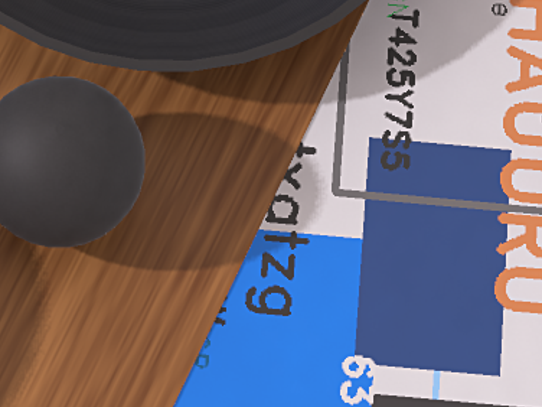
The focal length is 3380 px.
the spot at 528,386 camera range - 33.6 in
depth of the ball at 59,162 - 32.4 in
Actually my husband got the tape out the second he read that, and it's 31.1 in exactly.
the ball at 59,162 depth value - 31.1 in
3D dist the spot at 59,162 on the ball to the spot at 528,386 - 5 in
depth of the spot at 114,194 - 31.4 in
